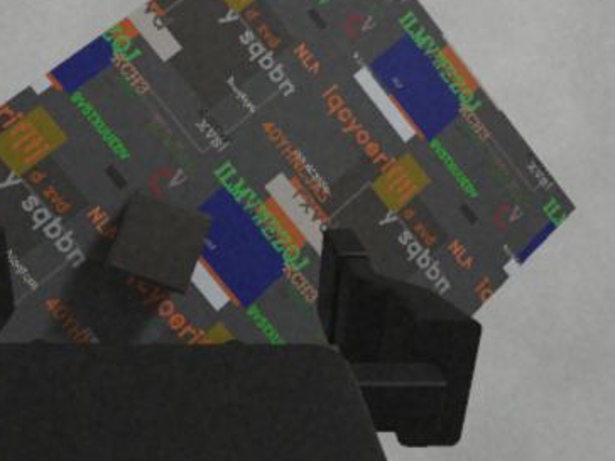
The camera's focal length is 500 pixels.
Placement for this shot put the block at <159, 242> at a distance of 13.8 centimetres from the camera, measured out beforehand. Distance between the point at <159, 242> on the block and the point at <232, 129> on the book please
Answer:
5.2 centimetres
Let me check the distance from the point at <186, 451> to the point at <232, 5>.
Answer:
15 centimetres
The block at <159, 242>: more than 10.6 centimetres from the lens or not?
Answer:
yes
